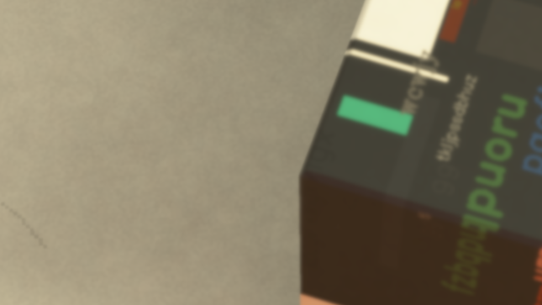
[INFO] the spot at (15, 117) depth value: 0.333 metres
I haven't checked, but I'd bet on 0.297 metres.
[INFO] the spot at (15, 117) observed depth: 0.333 metres
